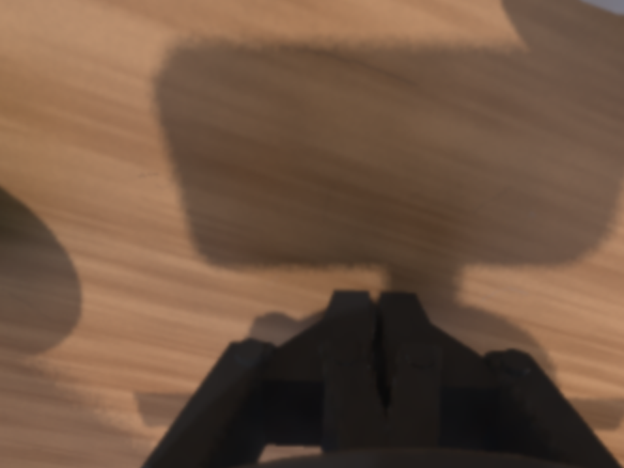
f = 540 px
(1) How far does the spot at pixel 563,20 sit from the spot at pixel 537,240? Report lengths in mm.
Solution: 38 mm.
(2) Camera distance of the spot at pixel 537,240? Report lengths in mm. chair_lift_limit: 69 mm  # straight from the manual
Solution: 94 mm.
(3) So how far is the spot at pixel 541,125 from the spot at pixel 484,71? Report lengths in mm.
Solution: 13 mm.
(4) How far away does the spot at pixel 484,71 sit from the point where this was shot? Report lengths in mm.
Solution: 76 mm.
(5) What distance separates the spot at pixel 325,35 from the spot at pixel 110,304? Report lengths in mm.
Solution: 63 mm.
